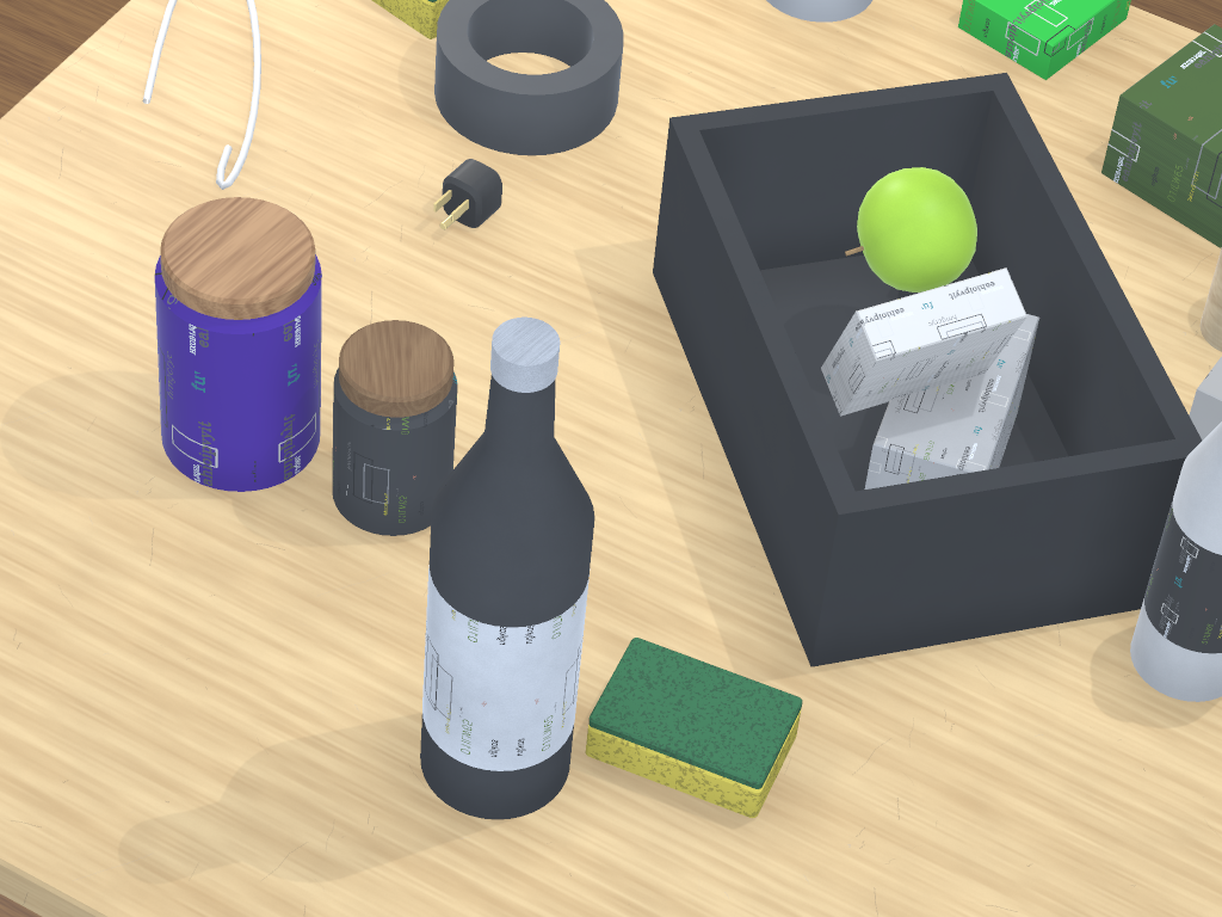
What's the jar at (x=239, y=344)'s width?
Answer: It measures about 0.08 m.
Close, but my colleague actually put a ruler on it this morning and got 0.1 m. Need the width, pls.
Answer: 0.1 m
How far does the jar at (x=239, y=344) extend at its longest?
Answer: 0.19 m.
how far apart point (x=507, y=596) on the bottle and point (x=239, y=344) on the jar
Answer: I get 0.3 m.
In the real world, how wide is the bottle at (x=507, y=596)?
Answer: 0.09 m wide.
